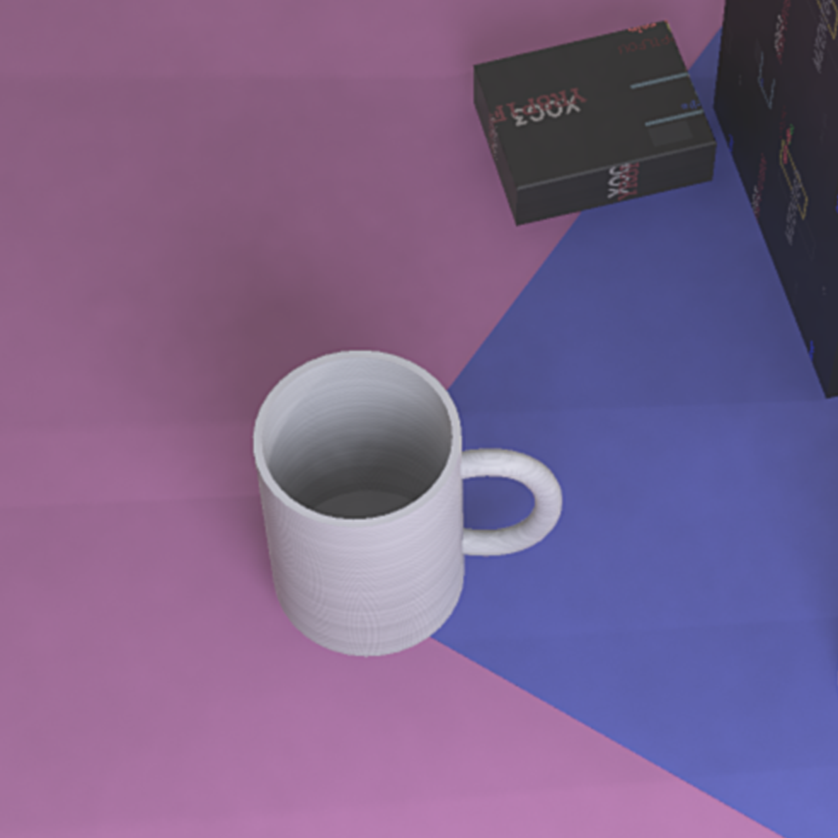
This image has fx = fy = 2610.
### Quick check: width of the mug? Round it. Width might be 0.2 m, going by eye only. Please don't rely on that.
approx. 0.09 m

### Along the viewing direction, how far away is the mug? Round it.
approx. 1.03 m

